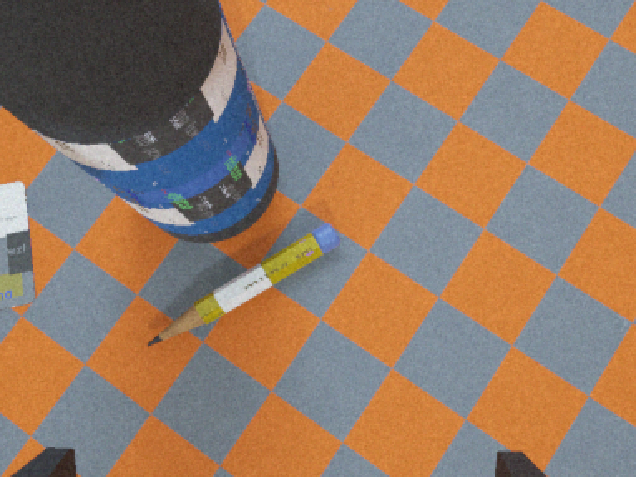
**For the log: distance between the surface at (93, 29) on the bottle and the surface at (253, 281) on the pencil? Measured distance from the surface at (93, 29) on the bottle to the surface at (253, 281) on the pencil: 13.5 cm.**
13.5 cm

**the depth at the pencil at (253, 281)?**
24.8 cm

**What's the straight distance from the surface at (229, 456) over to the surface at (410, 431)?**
7.1 cm

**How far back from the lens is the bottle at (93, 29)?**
12.8 cm

